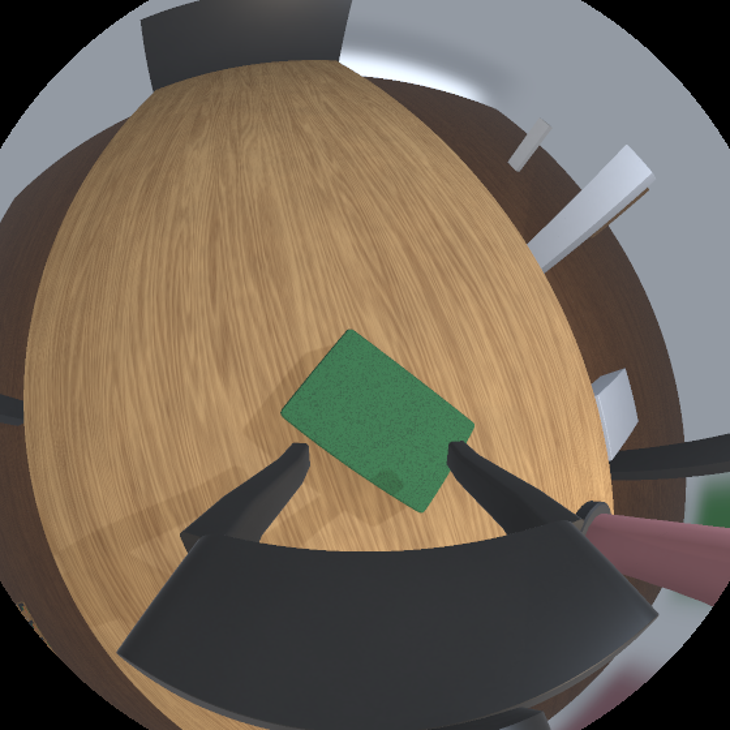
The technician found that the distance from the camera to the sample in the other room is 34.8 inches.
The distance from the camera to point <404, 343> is 8.2 inches.
